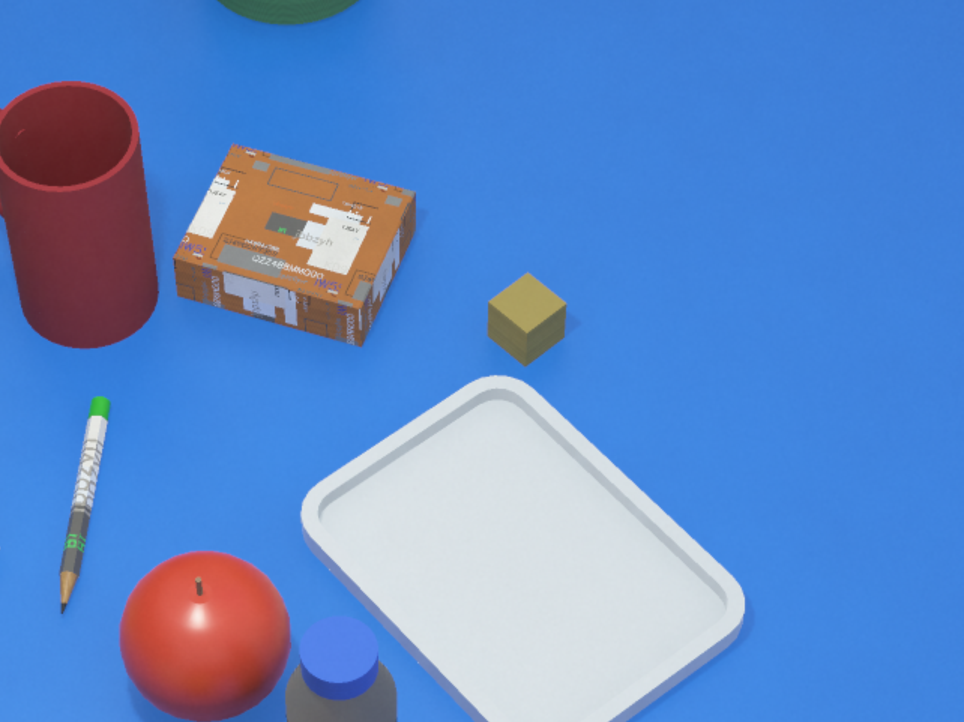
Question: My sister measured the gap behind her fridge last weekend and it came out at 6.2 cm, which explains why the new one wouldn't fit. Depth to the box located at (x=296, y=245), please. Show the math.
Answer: Actual size ≈ 9.7 cm
Edges: (195, 216), (395, 271)
Size in the image = √((395 − 195)² + (271 − 216)²) = 207 px
Focal length ≈ 2740 px
Distance = focal length × actual size / size in the image = 2740 × 9.7 / 207 = 128.4 cm
